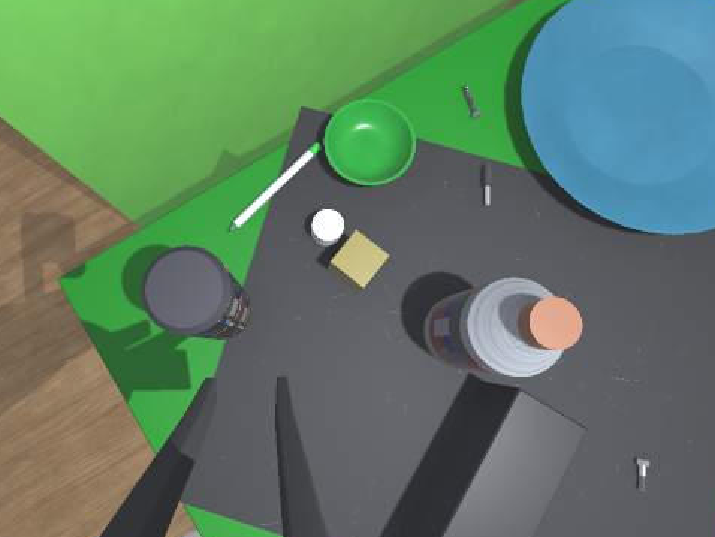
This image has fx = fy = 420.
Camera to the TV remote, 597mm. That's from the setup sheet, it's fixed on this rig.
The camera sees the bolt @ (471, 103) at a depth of 430mm.
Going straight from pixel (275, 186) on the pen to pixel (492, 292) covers 204mm.
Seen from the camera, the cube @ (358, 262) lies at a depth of 352mm.
